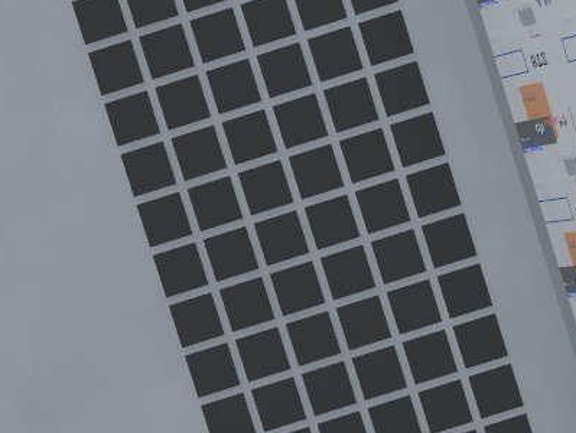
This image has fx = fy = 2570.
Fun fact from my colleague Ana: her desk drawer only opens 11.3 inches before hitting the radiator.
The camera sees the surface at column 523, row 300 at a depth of 36.5 inches.
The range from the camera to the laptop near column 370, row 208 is 36.3 inches.
